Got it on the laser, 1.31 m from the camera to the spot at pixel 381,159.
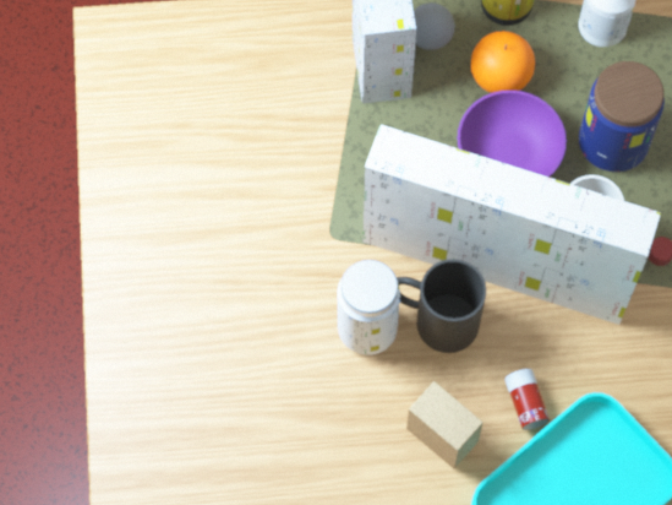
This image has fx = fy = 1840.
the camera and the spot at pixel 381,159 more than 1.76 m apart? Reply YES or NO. NO
